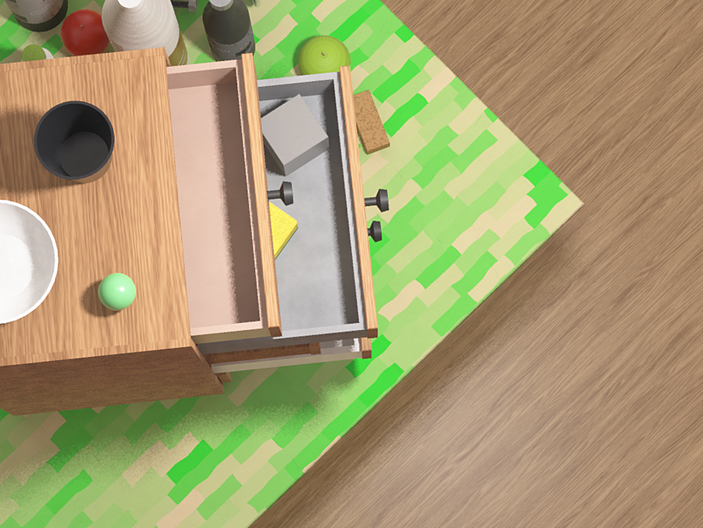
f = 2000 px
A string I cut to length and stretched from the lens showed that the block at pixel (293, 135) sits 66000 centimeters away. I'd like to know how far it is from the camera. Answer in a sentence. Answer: About 230 centimeters, going by the photo. Is 66000 centimeters a typo?
